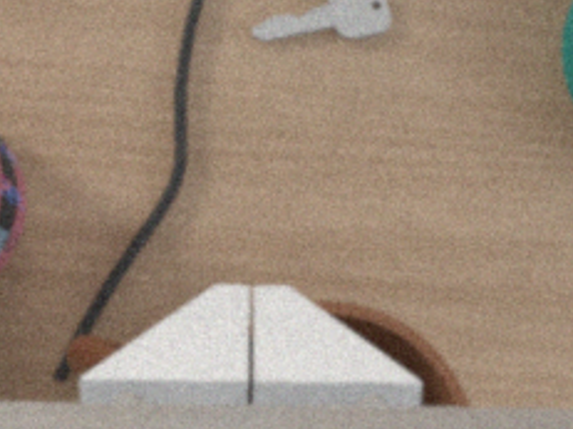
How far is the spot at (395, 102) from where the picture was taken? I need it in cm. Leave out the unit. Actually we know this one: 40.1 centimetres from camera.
40.1
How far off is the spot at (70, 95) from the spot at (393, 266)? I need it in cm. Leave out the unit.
18.4
